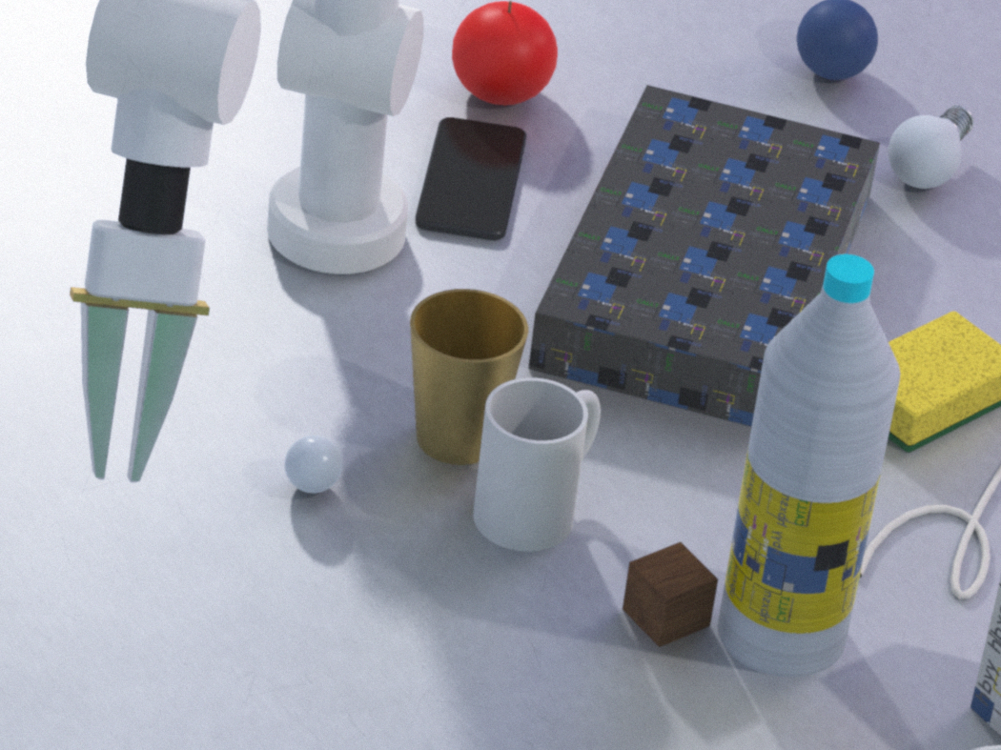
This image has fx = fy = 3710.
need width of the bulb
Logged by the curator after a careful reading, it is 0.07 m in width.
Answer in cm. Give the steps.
True span = 7.0 cm, as given
Answer: 7.0 cm
